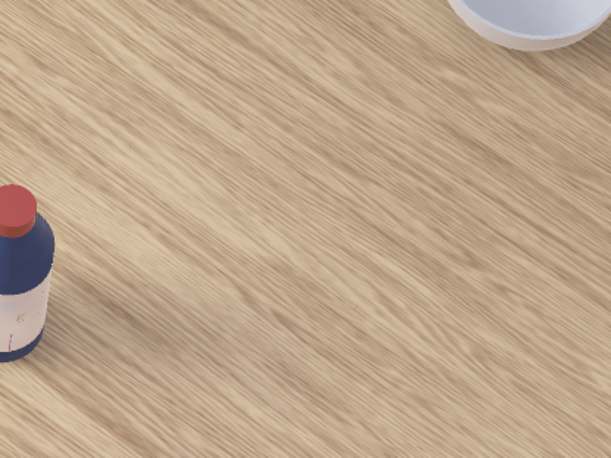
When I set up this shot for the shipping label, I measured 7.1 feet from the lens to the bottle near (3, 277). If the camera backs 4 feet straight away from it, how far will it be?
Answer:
11.1 feet.
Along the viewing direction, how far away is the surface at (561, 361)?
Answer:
7.6 feet.
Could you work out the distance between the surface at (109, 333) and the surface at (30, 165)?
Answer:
0.4 feet.
